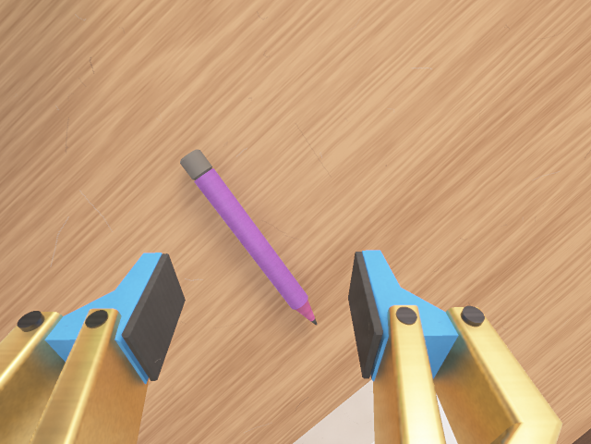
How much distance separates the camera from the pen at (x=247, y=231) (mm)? 138 millimeters
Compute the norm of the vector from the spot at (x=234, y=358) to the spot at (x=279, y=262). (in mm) 63 millimeters
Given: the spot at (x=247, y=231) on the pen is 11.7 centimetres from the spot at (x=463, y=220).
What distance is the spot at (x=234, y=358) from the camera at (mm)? 162 millimeters
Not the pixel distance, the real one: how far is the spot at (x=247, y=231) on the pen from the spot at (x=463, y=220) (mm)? 117 millimeters
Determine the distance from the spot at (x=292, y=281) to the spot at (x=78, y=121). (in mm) 118 millimeters
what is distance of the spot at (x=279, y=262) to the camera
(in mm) 145 millimeters
